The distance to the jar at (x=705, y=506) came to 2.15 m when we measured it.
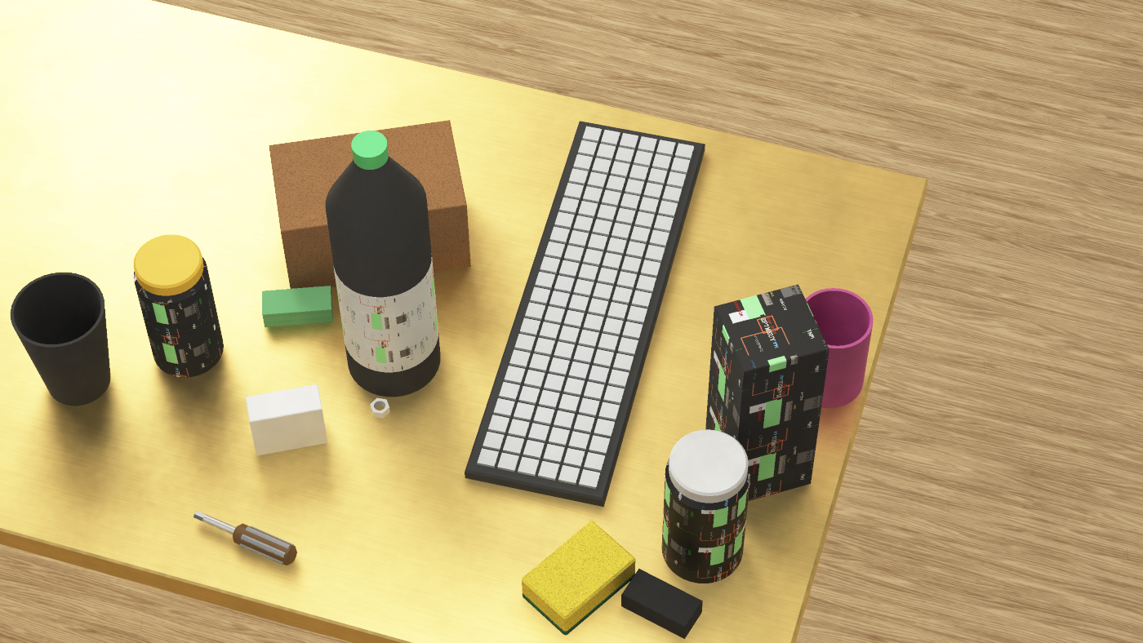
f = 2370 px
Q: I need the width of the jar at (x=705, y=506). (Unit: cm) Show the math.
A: Distance from the camera ≈ 215.0 cm (your figure)
Endpoints: (664, 504), (746, 508)
Apparent size = √((746 − 664)² + (508 − 504)²) = 82 px
Real size = distance from the camera × apparent size ÷ focal length = 215.0 × 82 ÷ 2370 = 7.4 cm
